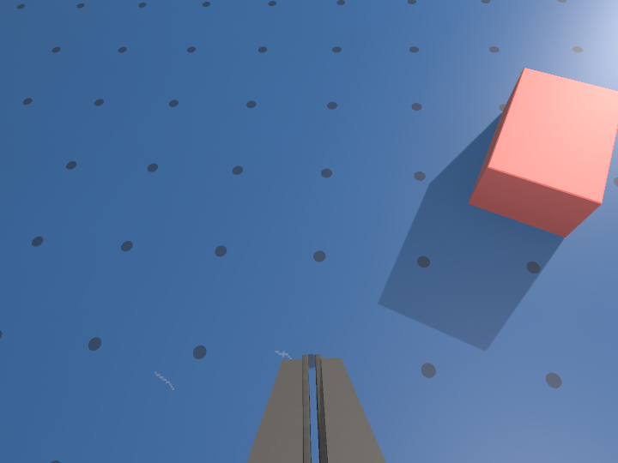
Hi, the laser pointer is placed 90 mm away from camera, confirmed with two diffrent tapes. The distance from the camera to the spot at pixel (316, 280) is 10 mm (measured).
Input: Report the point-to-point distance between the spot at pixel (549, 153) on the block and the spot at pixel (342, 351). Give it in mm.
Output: That's roughly 98 mm.
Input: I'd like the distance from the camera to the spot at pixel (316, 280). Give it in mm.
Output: That 10 mm doesn't fit this picture. I'd estimate 148 mm.
